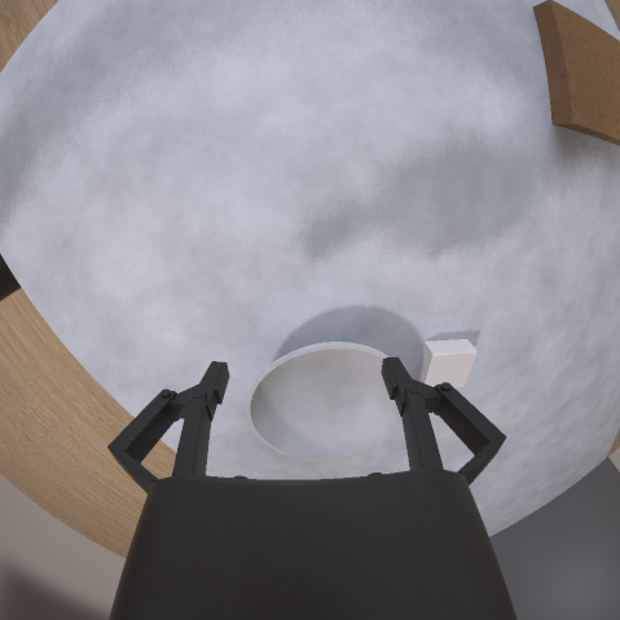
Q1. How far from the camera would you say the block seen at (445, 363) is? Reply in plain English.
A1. The block seen at (445, 363) sits about 22.9 centimeters away.

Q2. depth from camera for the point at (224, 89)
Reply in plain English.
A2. Looks like 15 centimeters.

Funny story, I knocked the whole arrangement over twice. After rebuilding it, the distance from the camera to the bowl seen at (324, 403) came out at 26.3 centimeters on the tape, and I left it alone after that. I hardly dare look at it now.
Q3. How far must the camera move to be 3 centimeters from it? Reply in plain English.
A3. It works out to 23.3 centimeters.

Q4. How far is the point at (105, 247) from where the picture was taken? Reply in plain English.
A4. Depth: 19.1 centimeters.

